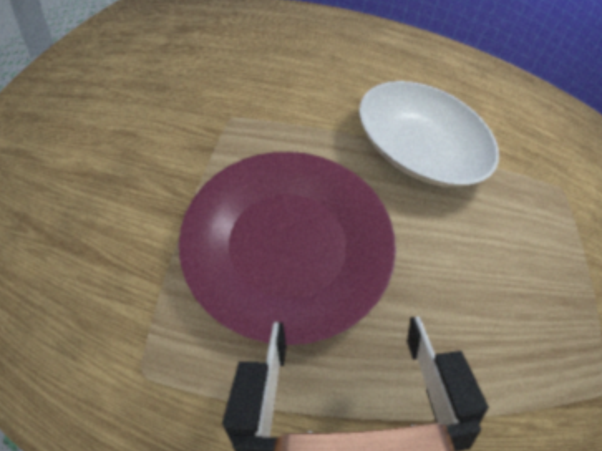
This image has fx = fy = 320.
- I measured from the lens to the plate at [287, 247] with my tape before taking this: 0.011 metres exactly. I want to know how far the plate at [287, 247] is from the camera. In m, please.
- Roughly 0.231 metres. The 0.011 metres figure must have the wrong number or unit.
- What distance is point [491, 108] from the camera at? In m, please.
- 0.369 metres
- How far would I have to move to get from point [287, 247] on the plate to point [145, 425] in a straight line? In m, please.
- 0.164 metres
